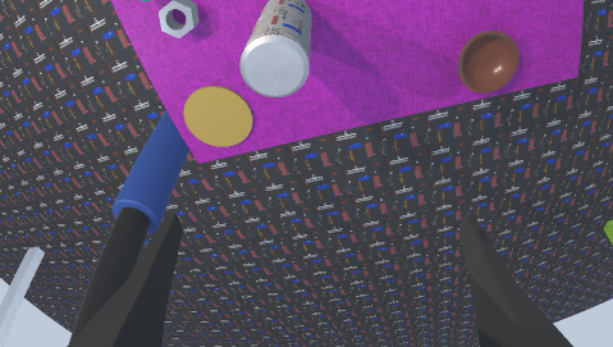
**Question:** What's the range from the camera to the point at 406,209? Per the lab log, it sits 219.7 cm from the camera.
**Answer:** 219.7 cm

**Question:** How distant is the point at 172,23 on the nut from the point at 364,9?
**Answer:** around 23.9 cm

